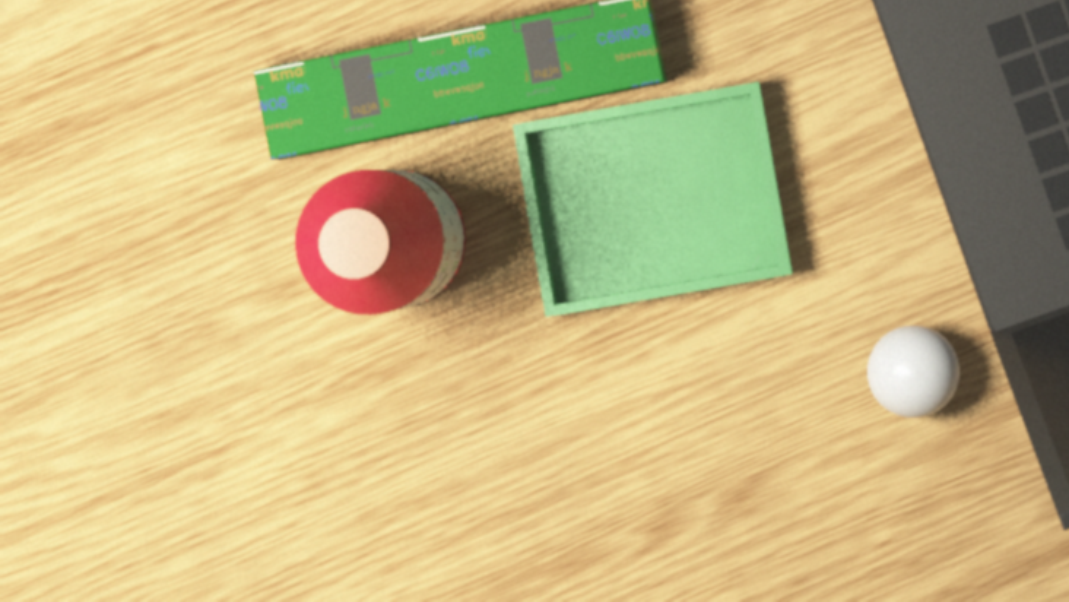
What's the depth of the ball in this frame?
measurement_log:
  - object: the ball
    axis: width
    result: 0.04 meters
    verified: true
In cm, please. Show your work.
Real size ≈ 4.0 cm (from the question)
Opposite edges: (868, 371), (958, 371)
Size in pixels = 958 - 868 = 90 px
Focal length ≈ 5490 px
Depth = focal length * real size / size in pixels = 5490 * 4.0 / 90 = 244.0 cm
